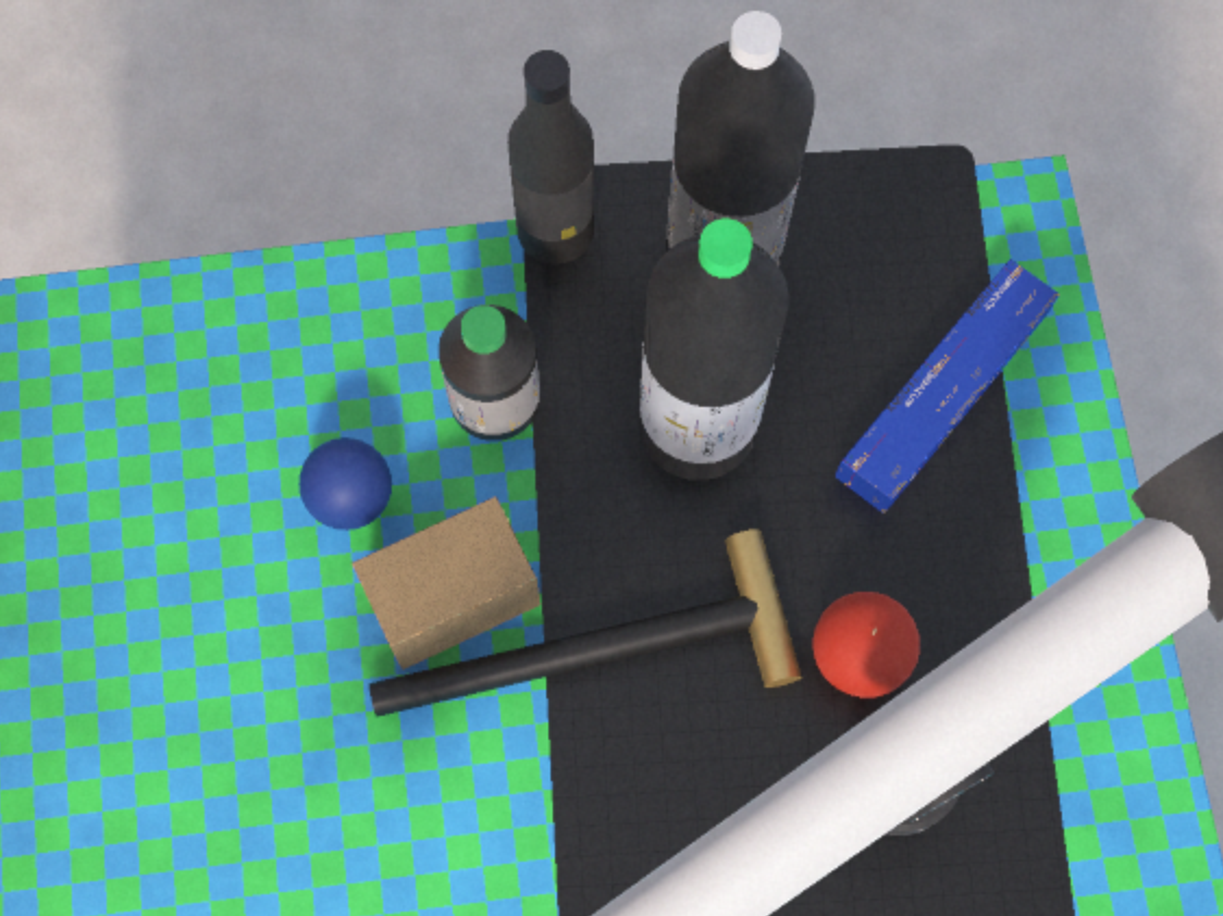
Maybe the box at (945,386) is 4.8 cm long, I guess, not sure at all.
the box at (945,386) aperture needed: 4.6 cm
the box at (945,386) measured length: 21.1 cm
